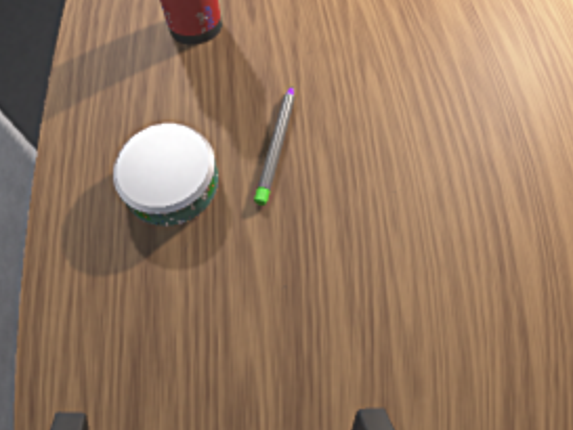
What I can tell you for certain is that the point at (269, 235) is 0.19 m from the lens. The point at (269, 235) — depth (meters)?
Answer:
0.19
